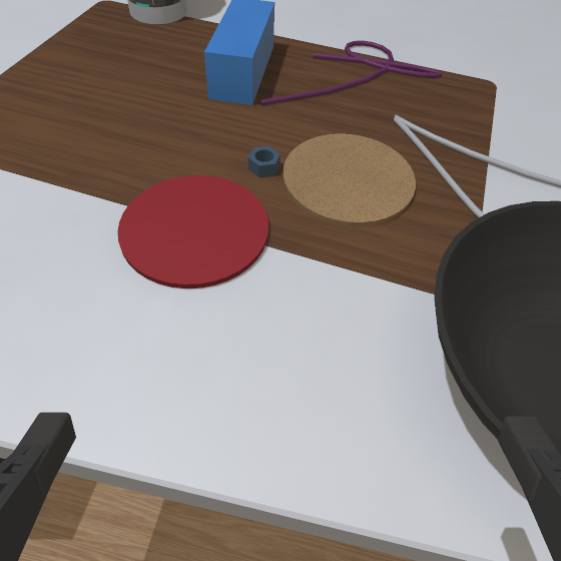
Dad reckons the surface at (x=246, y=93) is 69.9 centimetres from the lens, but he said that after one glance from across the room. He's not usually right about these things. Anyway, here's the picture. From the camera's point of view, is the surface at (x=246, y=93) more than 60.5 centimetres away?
No.

